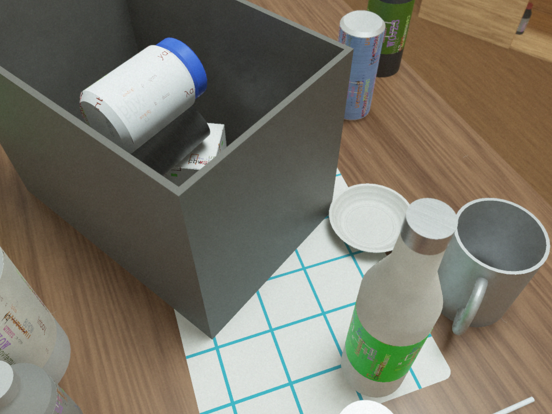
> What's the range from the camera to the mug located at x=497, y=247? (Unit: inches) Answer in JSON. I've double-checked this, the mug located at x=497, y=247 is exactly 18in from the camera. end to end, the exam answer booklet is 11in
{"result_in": 18}
